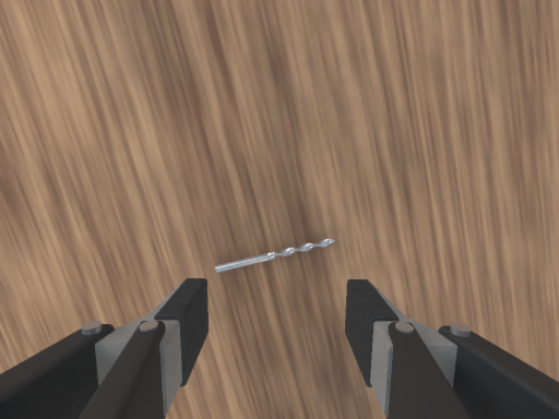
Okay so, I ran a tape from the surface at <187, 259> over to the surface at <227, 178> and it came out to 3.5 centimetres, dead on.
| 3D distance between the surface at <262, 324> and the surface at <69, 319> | 7.7 centimetres. |
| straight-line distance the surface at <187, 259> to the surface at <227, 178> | 3.5 centimetres. |
